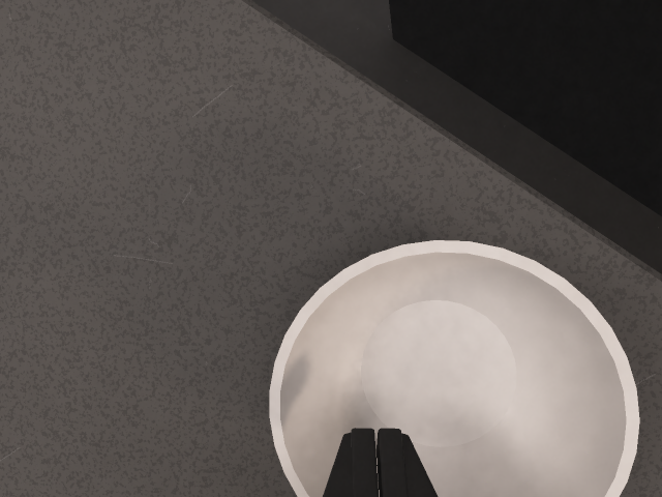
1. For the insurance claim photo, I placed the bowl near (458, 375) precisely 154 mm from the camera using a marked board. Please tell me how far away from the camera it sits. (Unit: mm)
154 mm
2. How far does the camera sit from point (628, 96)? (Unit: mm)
519 mm
